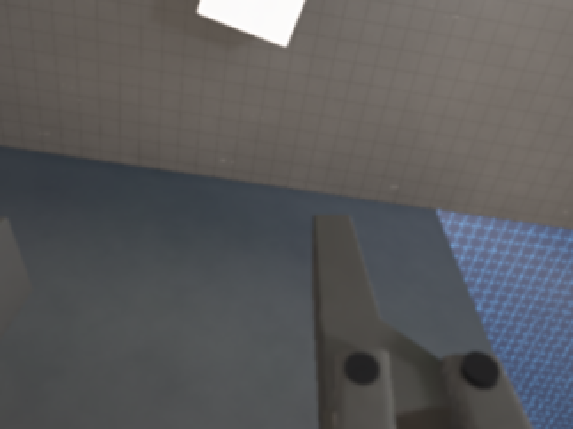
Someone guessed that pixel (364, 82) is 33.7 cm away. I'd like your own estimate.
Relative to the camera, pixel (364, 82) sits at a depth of 39.5 cm.
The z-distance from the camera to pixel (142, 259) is 69.6 cm.
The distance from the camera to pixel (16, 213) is 72.6 cm.
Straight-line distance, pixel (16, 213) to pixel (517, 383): 175.8 cm.
